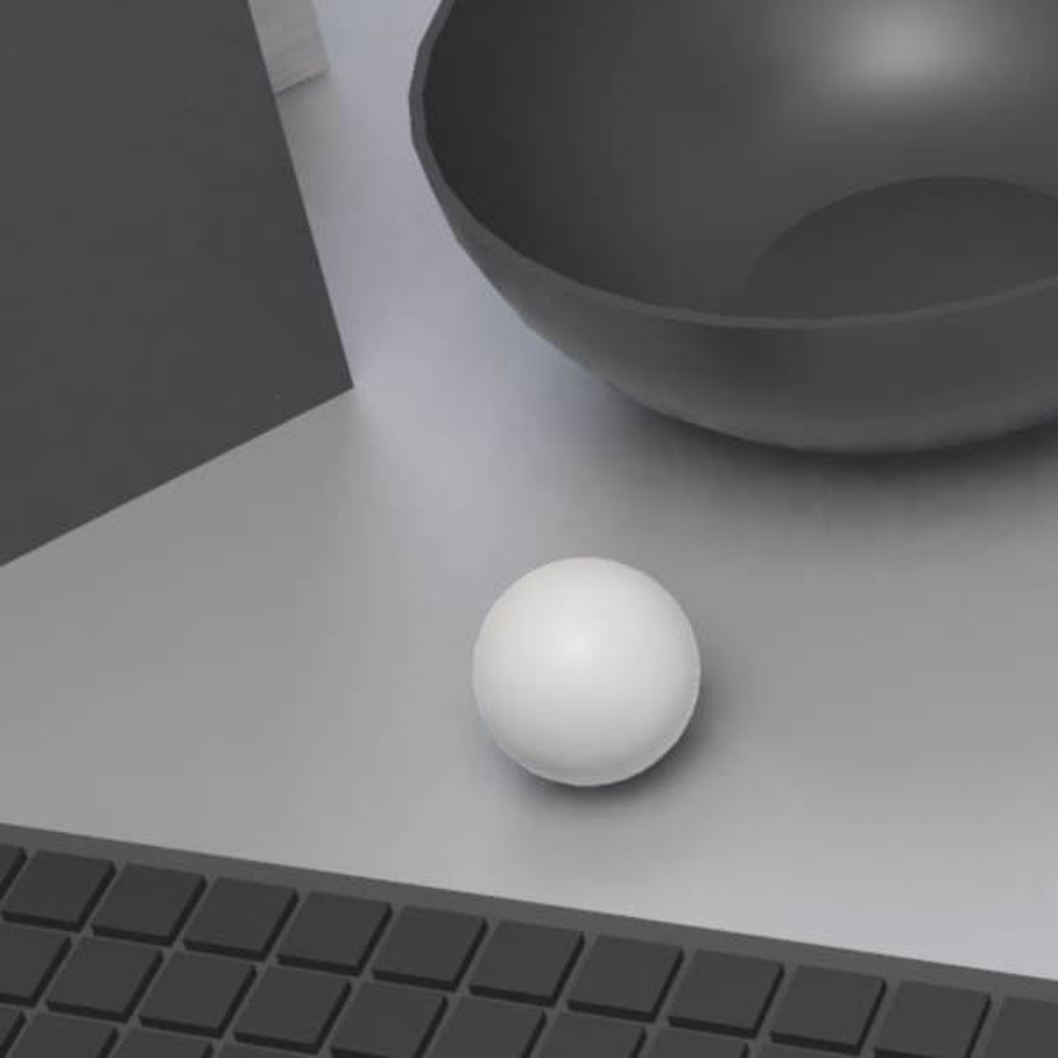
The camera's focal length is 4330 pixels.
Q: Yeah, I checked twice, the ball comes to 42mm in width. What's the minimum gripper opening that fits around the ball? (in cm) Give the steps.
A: Actual size = 4.2 cm (from the question)
There's nothing to calculate: the width is 4.2 cm.
